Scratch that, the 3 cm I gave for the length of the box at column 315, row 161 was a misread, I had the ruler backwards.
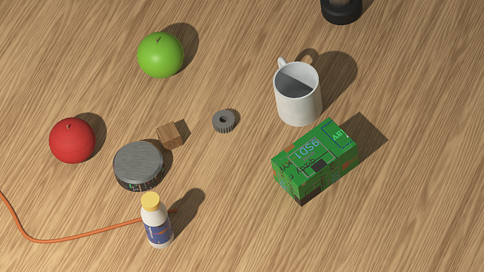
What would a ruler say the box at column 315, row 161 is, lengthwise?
14 cm.
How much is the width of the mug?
8 cm.
